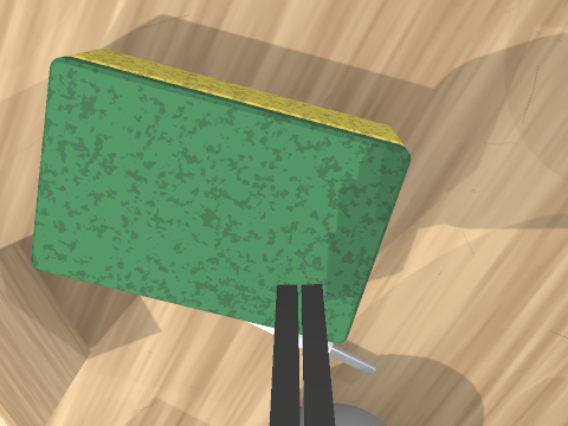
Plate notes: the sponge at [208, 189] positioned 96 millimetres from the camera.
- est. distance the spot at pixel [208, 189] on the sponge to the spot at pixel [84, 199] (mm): 23
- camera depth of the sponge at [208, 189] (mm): 96
